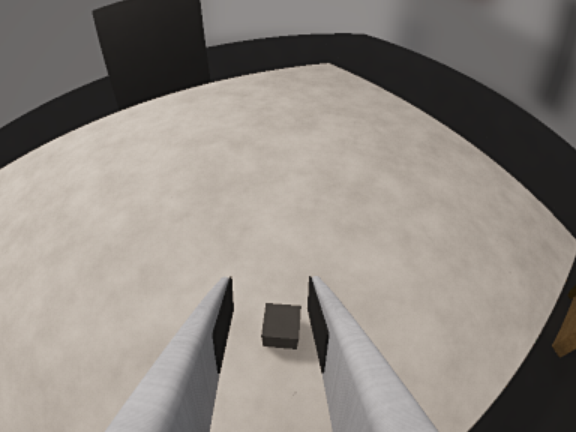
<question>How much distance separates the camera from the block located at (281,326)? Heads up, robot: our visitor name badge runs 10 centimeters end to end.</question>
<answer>22.4 centimeters</answer>
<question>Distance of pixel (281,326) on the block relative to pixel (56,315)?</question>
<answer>27.2 centimeters</answer>
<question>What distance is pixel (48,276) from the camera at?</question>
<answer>27.1 centimeters</answer>
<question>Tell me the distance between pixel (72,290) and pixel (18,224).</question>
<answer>23.9 centimeters</answer>
